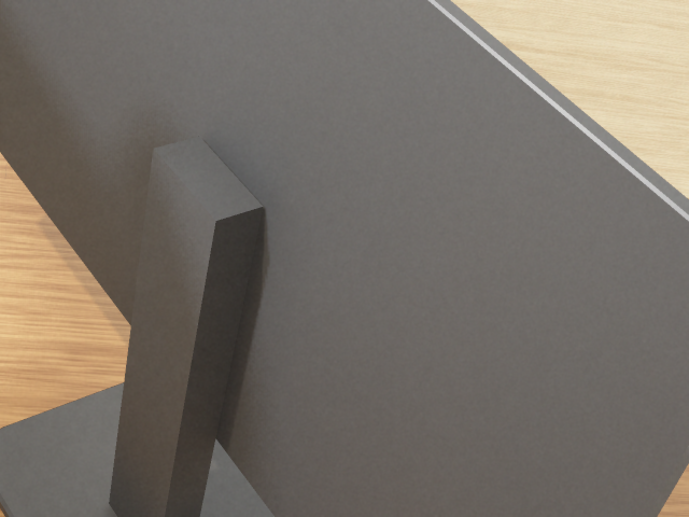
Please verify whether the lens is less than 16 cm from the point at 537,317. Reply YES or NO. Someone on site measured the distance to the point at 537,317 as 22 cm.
NO
